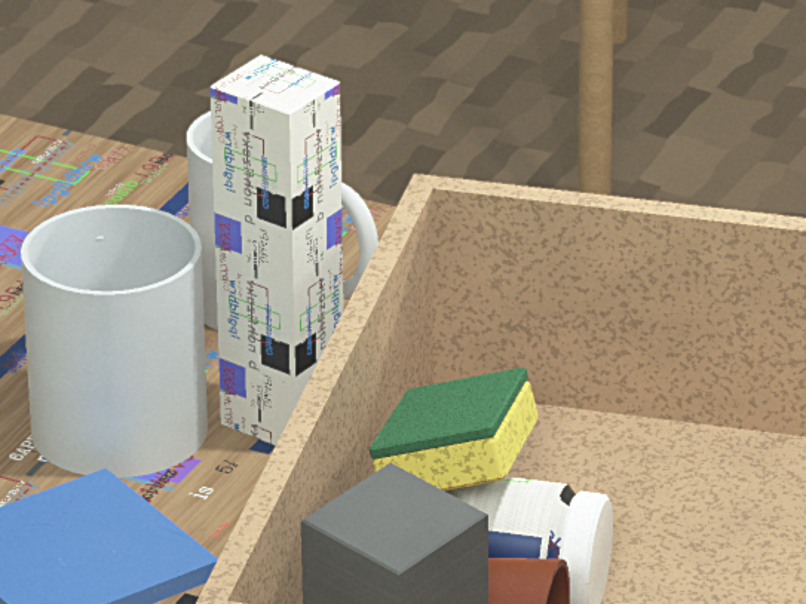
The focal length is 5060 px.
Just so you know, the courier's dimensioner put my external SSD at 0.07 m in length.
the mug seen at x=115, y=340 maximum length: 0.14 m
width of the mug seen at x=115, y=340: 0.09 m
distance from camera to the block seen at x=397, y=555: 2.22 m
